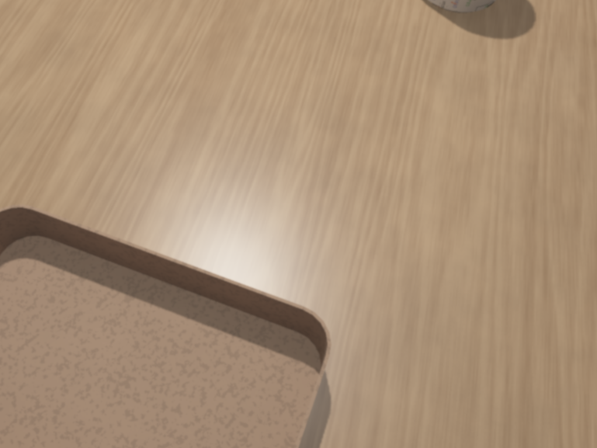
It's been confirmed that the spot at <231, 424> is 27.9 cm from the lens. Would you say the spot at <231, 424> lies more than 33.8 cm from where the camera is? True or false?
False.

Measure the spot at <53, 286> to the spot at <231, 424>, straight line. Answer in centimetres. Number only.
11.2

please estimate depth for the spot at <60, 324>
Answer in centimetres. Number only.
29.6

